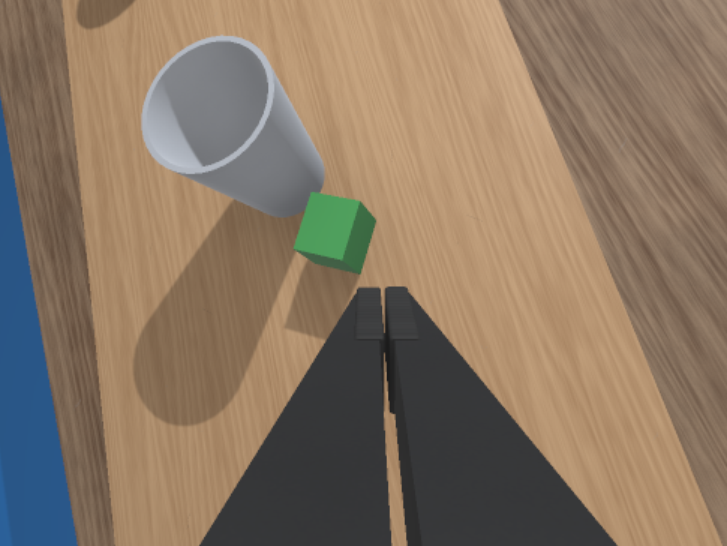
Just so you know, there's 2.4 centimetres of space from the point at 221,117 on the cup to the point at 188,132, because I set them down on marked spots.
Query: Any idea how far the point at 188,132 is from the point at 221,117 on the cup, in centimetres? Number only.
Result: 2.4
